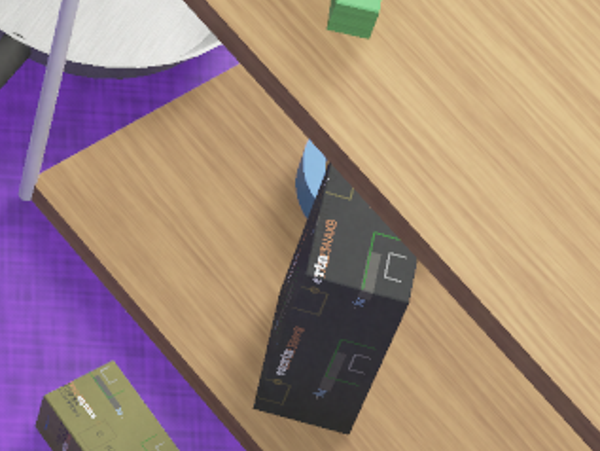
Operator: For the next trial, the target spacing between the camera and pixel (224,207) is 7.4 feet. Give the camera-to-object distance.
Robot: 5.8 feet
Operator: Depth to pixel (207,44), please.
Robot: 6 feet
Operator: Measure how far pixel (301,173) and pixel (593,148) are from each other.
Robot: 1.1 feet
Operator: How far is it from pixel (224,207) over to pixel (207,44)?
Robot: 0.4 feet
